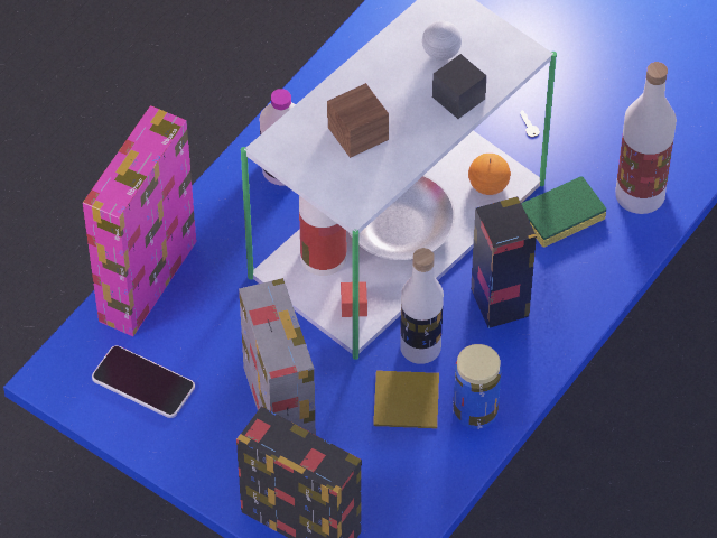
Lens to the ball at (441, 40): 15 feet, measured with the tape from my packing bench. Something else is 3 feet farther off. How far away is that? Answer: 18 feet
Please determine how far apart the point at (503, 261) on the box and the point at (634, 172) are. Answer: Approx. 1 foot
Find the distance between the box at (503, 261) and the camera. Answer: Approx. 15 feet
